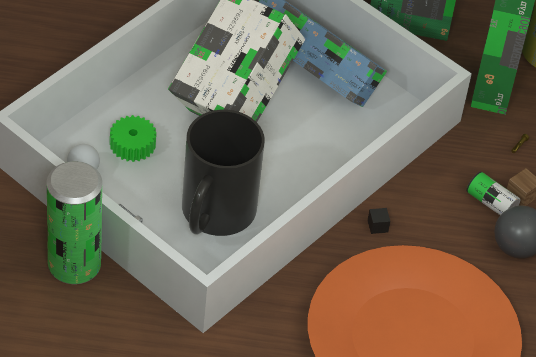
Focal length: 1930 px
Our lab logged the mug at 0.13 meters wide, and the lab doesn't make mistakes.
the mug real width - 0.13 meters
